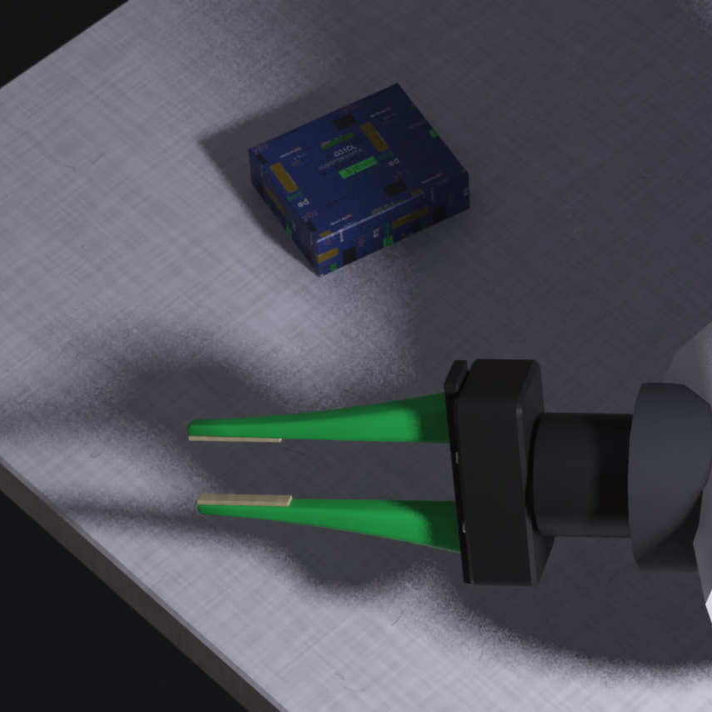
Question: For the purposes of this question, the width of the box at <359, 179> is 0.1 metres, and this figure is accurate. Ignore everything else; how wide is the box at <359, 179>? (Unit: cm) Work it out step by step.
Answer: Physical span = 10.0 cm (given)
No estimate is needed, so the answer is 10.0 cm.
